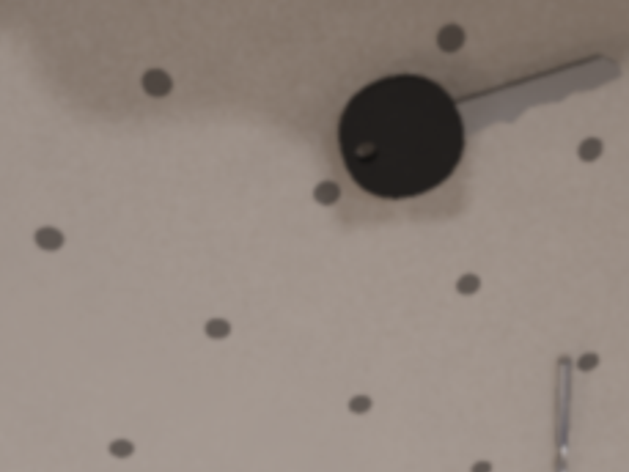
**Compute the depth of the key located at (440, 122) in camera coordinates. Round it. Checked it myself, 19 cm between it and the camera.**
19 cm

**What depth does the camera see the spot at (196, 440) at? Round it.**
23 cm

